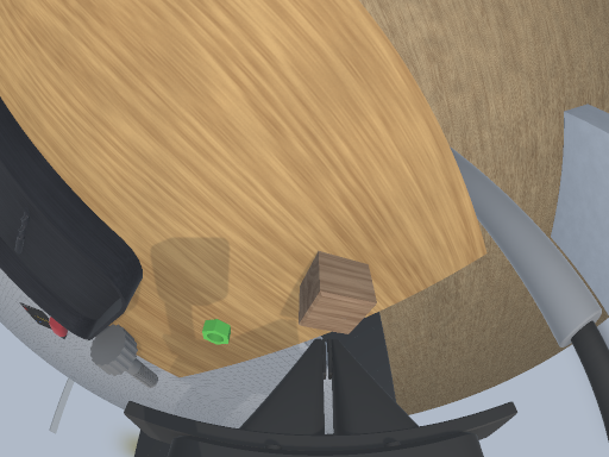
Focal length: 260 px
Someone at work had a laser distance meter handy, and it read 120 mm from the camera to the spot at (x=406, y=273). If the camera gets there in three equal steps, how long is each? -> Going by the figure you gave, it's 40 mm.
